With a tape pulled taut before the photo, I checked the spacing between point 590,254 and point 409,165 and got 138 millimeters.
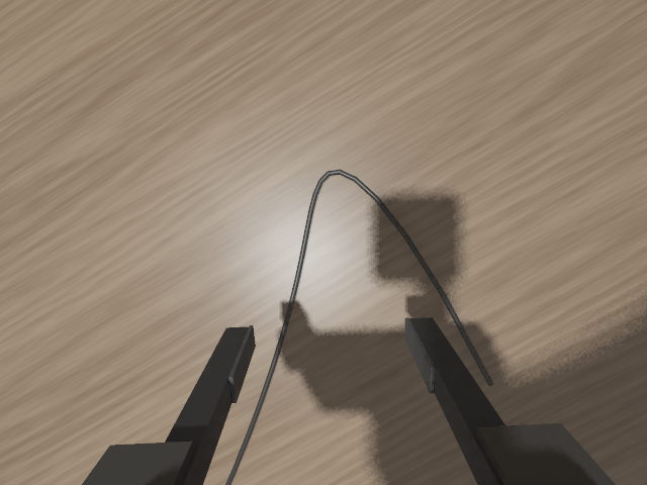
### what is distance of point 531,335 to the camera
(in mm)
223 millimeters

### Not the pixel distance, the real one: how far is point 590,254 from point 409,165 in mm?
138 millimeters

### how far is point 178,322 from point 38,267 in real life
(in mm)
119 millimeters

